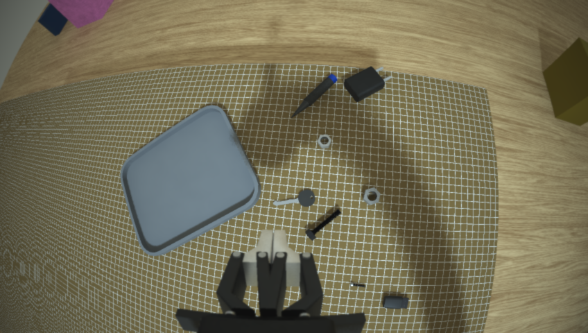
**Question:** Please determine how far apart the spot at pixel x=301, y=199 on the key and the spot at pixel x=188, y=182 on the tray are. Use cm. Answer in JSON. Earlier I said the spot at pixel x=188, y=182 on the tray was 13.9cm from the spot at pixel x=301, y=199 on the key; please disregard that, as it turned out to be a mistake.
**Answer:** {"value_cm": 16.3}

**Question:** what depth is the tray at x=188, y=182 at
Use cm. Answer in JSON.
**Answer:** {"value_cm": 34.6}

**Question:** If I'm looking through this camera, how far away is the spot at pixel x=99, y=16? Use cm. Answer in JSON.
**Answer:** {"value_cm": 151.7}

